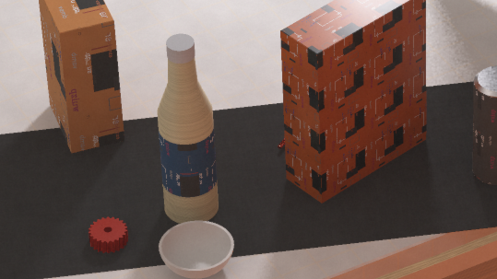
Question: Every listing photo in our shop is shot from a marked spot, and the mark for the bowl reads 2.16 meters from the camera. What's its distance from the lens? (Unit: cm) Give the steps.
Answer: Depth = 216.0 cm (given)
So the depth is 216.0 cm.
